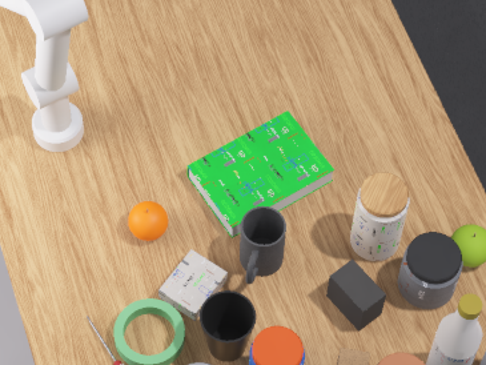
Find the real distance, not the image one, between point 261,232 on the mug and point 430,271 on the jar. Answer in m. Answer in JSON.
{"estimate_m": 0.27}

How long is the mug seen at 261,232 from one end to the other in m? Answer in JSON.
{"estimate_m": 0.11}

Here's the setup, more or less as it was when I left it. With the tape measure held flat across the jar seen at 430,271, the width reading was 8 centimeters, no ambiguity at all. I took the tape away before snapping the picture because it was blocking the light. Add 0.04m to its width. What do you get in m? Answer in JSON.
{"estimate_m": 0.12}

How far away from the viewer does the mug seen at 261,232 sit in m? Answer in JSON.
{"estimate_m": 2.14}

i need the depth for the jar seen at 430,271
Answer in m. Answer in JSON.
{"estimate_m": 2.02}

